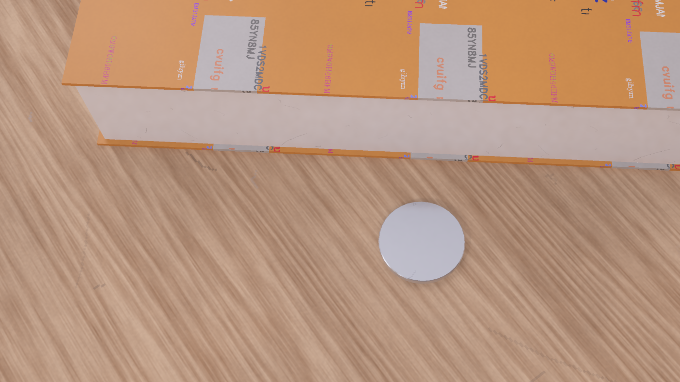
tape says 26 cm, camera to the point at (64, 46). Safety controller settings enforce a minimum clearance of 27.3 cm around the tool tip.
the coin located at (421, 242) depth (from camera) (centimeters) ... 22.8
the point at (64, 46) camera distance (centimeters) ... 26
